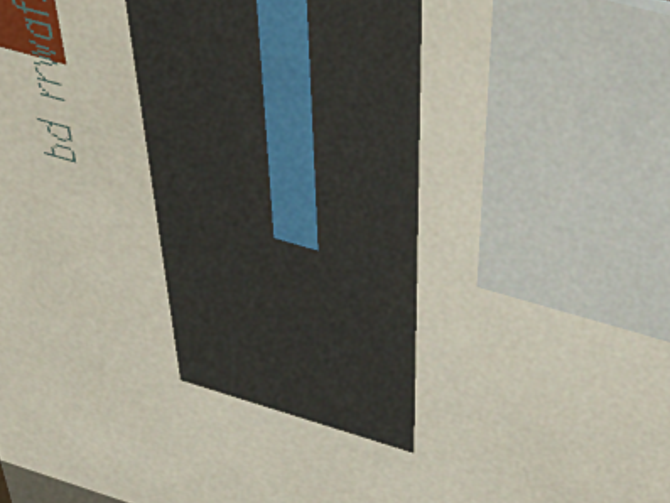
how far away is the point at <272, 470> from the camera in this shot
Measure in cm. I'd say 22.2 centimetres.
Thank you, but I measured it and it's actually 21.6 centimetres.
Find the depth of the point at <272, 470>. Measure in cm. Based on your figure, 21.6 centimetres.
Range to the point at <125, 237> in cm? 19.4 centimetres from the camera.
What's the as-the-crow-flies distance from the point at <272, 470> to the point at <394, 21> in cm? It comes to 7.7 centimetres.
